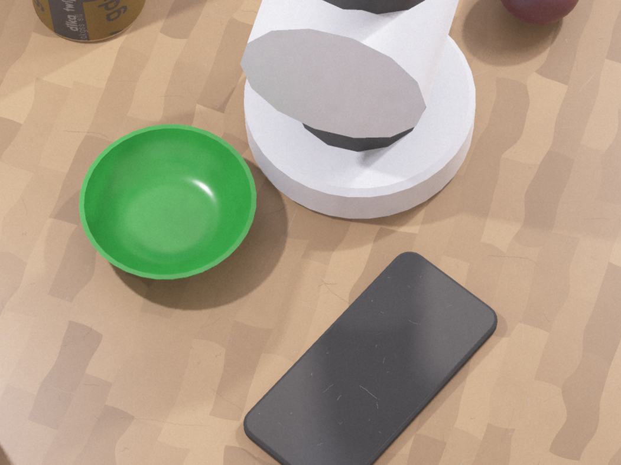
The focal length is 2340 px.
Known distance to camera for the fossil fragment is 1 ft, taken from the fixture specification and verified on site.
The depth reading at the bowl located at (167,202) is 5 ft.
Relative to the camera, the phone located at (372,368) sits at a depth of 5 ft.
